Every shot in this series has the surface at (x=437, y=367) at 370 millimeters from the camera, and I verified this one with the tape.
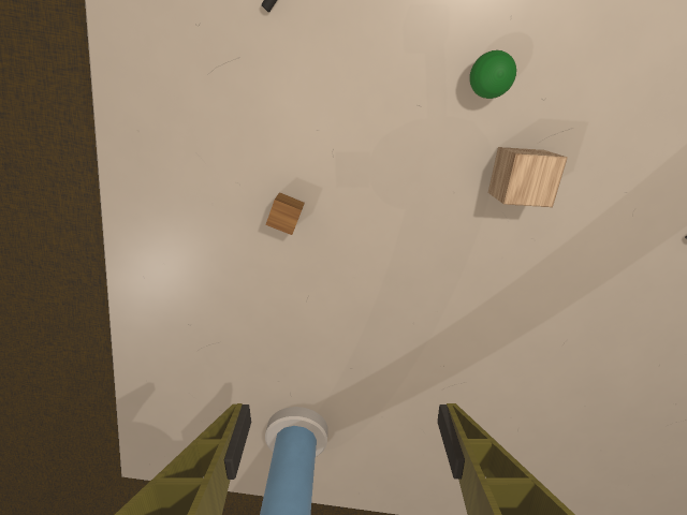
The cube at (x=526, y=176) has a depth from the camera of 257 millimeters.
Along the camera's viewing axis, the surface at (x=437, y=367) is 370 millimeters out.
